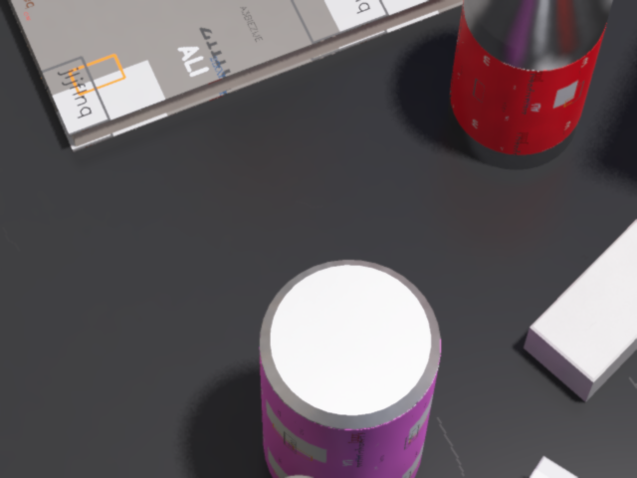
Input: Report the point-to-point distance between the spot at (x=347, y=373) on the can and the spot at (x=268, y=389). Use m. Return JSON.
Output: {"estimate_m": 0.033}
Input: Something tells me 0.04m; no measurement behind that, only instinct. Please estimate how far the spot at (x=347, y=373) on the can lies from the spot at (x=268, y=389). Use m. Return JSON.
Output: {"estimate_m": 0.033}
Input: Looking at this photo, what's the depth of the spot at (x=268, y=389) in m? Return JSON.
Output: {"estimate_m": 0.736}
